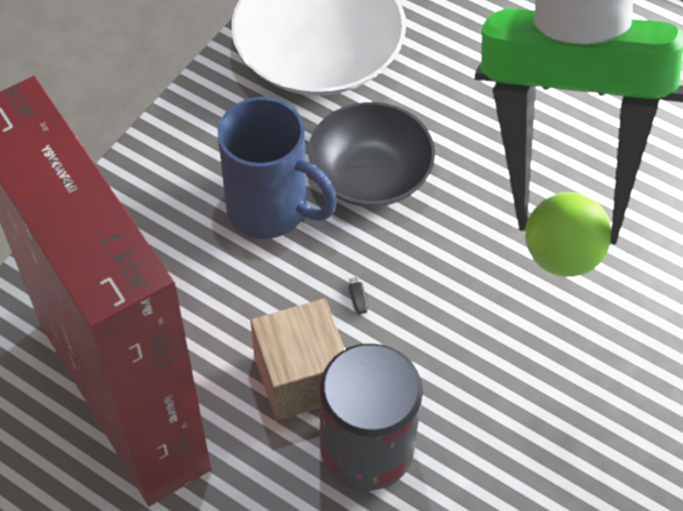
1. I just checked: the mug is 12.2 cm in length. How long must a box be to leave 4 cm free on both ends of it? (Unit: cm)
20.2 cm
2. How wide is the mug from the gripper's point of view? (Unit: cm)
approx. 7.5 cm
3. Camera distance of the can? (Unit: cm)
approx. 88.1 cm
